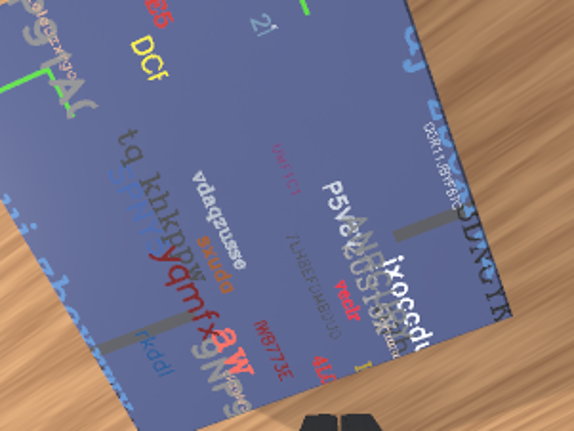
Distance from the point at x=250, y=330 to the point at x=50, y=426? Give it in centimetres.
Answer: 10.4 cm
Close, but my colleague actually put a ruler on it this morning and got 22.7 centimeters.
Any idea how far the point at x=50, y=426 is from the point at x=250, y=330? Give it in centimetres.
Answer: 22.7 cm
